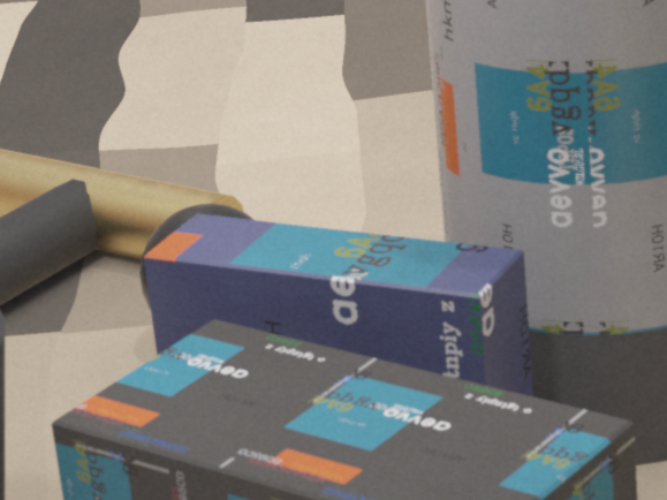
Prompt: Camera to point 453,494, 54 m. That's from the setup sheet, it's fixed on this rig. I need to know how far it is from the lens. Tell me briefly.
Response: Roughly 53.6 cm. The 54 m figure must have the wrong number or unit.

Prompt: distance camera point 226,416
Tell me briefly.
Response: Looks like 57.9 cm.

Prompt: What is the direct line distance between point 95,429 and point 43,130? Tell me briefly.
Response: approx 39.9 cm

